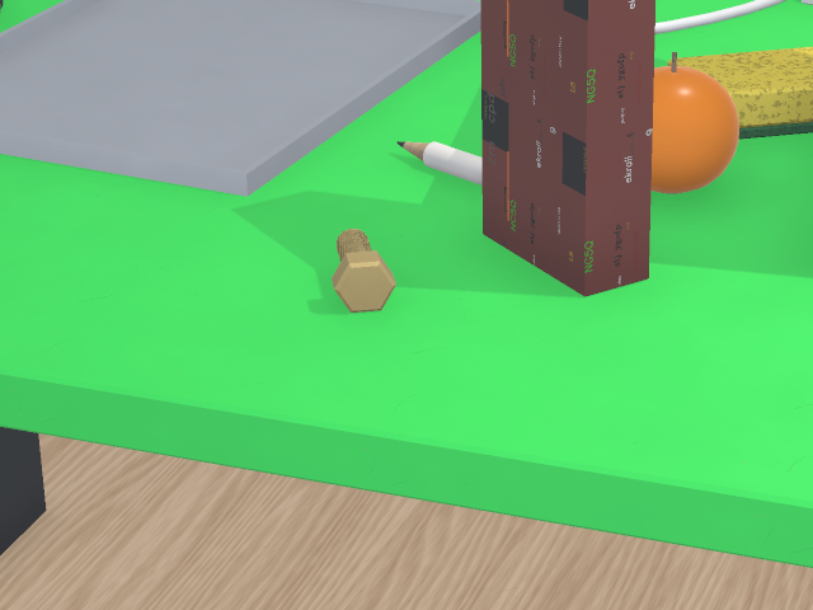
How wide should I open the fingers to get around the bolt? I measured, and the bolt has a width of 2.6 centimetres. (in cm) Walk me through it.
Actual size = 2.6 cm, as given
There's nothing to calculate: the width is 2.6 cm.
